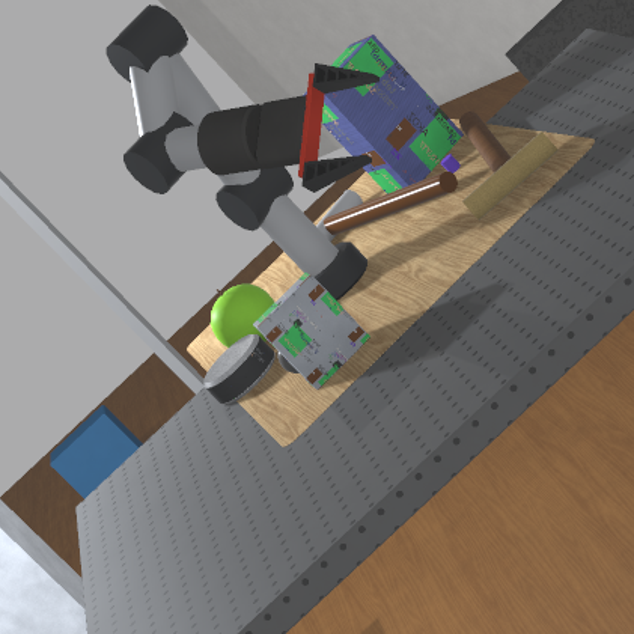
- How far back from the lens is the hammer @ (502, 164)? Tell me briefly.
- The camera is 2.09 m from the hammer @ (502, 164).
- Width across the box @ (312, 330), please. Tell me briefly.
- My estimate is 0.1 m.
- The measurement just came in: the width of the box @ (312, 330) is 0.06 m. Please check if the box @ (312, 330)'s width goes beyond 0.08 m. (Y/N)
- N.
